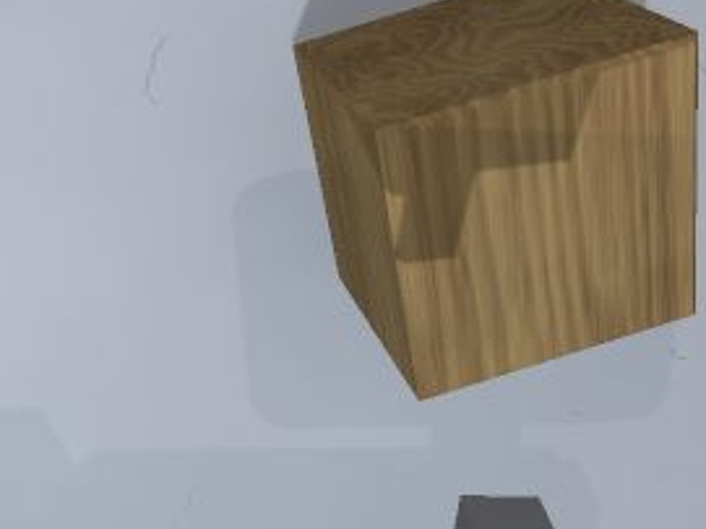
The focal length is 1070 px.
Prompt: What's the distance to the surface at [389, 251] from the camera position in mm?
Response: 144

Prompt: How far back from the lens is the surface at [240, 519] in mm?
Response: 206

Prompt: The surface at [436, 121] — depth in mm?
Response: 134

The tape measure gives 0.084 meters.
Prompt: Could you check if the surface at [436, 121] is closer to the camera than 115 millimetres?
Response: yes

